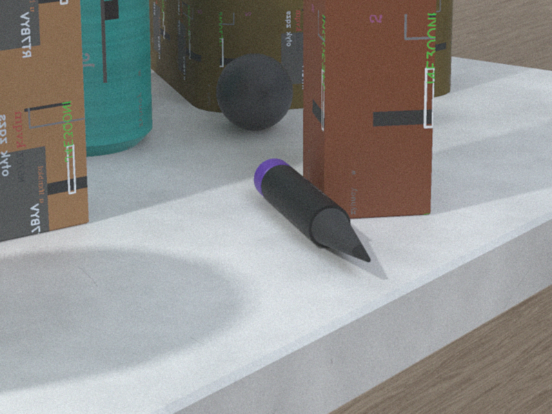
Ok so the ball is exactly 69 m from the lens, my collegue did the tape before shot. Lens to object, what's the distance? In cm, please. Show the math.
69 m can't be right, so I'll go by the picture.
Physical size: about 3.3 cm
Edges: (217, 91), (292, 91)
Apparent size = 292 - 217 = 75 px
Focal length: about 1600 px
Depth = focal length * physical size / apparent size = 1600 * 3.3 / 75 = 70.4 cm
